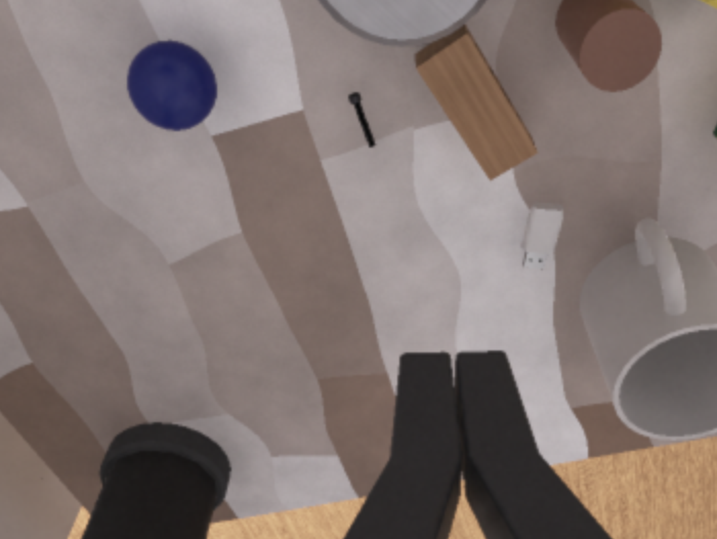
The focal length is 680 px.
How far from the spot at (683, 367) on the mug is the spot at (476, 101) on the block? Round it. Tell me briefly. I get 21 cm.
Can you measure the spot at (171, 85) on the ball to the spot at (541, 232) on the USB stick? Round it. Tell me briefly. About 20 cm, straight-line.
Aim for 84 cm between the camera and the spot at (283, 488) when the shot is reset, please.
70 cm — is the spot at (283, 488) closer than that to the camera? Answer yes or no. Yes.
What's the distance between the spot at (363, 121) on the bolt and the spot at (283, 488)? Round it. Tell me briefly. ~30 cm
